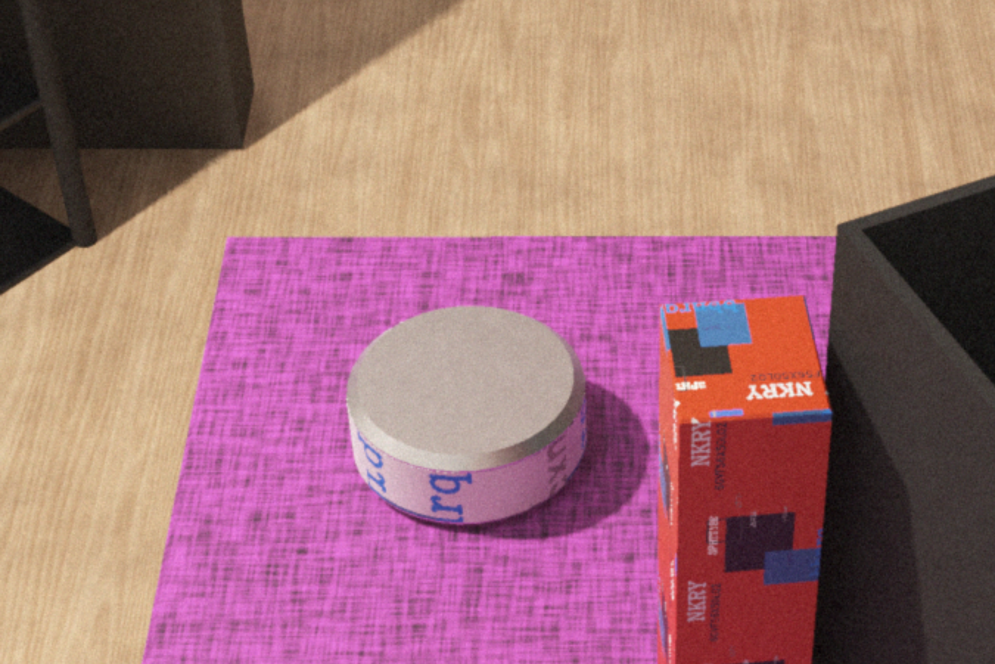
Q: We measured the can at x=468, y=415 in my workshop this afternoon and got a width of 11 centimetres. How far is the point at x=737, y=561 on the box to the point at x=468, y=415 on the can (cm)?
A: roughly 27.2 centimetres
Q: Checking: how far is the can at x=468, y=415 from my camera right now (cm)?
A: roughly 103.9 centimetres
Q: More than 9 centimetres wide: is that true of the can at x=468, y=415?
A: yep
